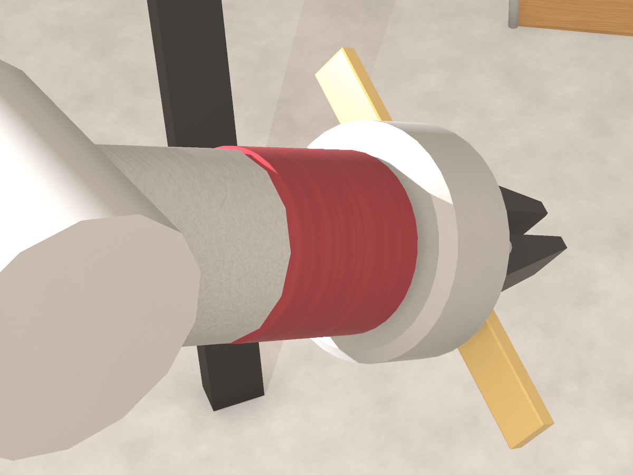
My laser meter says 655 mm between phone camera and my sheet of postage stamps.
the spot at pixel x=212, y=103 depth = 1637 mm
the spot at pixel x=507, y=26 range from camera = 2344 mm
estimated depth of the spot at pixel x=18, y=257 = 370 mm
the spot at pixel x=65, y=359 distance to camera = 396 mm
